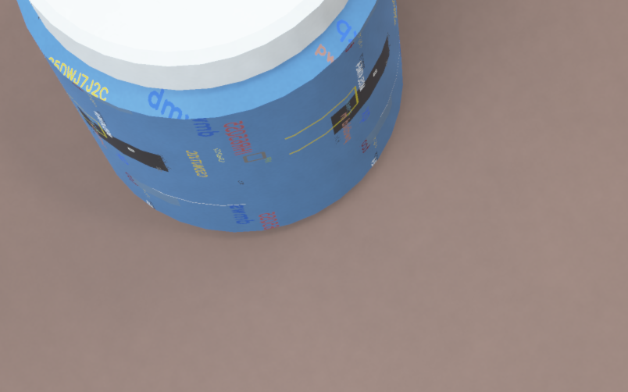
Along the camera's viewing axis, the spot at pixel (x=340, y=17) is 30 centimeters out.
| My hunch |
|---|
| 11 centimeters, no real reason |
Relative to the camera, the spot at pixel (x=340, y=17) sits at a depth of 30 centimeters.
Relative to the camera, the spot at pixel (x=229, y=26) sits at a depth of 28 centimeters.
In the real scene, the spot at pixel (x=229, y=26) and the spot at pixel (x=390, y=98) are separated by 8 centimeters, point to point.
